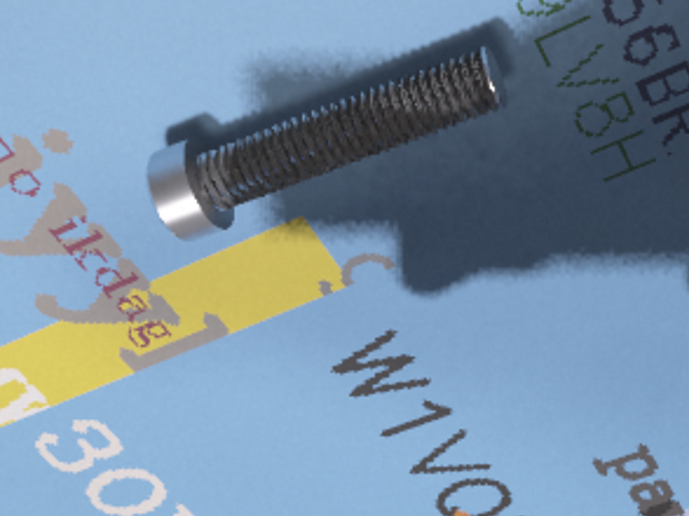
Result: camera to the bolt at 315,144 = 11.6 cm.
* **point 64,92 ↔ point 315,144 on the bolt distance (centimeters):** 2.6
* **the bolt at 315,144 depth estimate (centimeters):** 11.6
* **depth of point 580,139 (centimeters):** 12.1
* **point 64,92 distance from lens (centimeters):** 12.3
